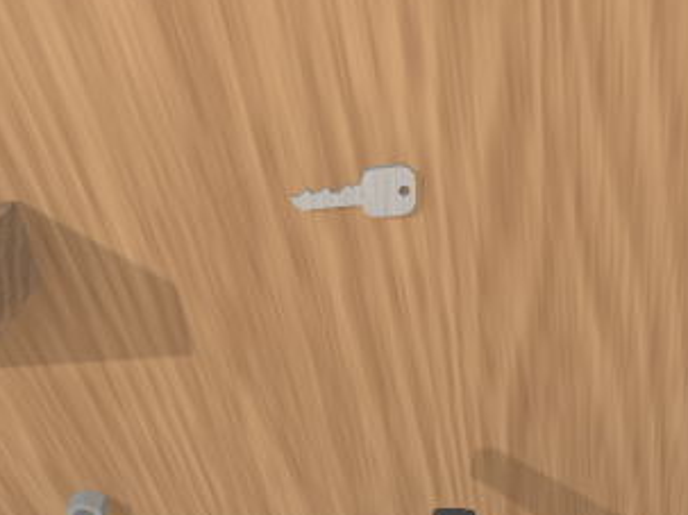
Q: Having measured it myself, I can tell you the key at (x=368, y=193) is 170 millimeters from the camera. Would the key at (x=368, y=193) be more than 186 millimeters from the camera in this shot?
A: no
